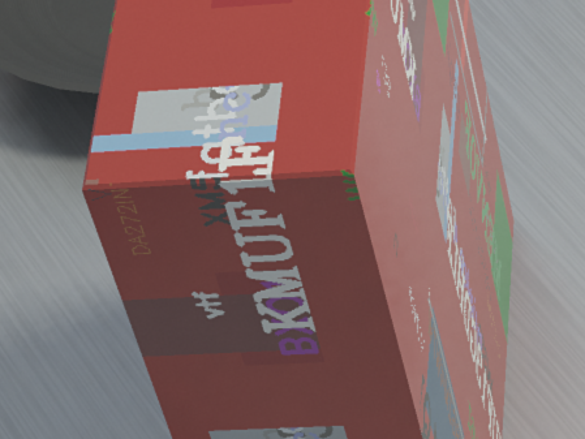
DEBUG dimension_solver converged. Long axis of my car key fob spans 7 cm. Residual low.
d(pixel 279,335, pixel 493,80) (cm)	25
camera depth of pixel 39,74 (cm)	87
